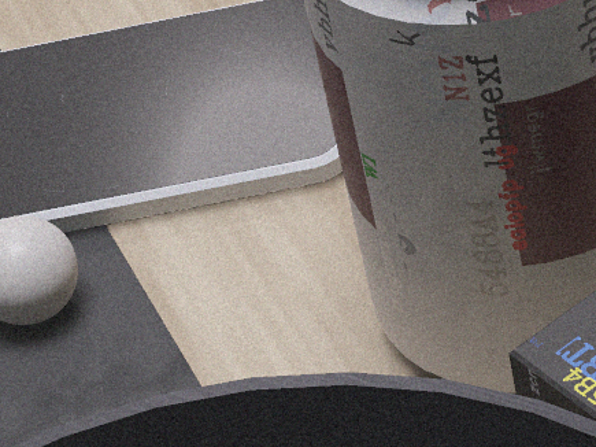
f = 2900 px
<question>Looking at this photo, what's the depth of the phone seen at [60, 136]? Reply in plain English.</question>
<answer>The camera is separated from the phone seen at [60, 136] by 729 mm.</answer>
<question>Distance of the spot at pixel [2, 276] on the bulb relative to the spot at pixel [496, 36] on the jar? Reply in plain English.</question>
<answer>The direct distance between the spot at pixel [496, 36] on the jar and the spot at pixel [2, 276] on the bulb works out to 160 mm.</answer>
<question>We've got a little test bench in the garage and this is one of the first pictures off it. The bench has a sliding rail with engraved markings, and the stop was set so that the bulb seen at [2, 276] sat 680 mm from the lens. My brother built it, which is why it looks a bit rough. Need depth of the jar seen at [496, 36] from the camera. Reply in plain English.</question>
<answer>The distance between the lens and the jar seen at [496, 36] is 573 mm.</answer>
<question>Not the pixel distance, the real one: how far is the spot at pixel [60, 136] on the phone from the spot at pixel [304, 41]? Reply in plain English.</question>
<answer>As the crow flies, the spot at pixel [60, 136] on the phone to the spot at pixel [304, 41] is 67 mm.</answer>
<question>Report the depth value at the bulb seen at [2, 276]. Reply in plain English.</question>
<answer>The range from the camera to the bulb seen at [2, 276] is 680 mm.</answer>
